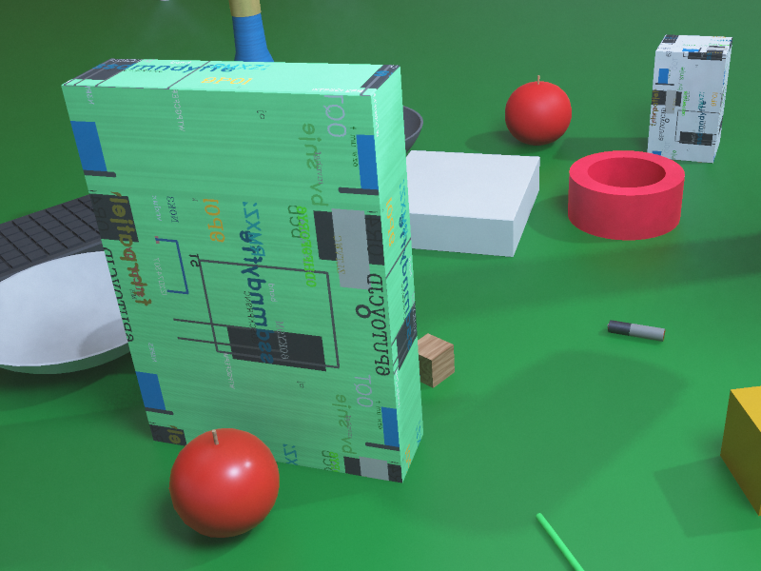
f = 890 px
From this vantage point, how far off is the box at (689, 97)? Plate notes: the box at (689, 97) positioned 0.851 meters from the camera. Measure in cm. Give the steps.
Distance = 85.1 cm (given)
No estimate is needed, so the answer is 85.1 cm.
